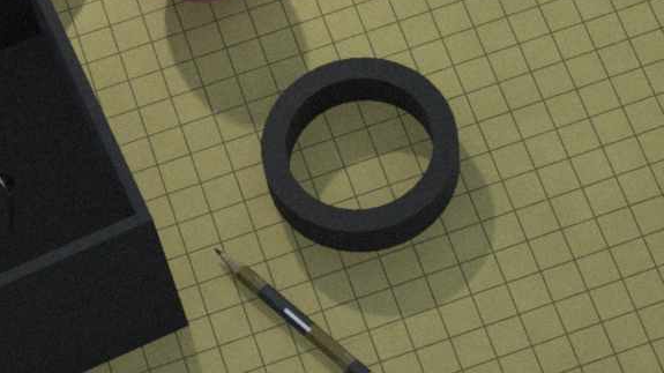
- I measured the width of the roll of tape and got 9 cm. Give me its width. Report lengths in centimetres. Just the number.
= 9
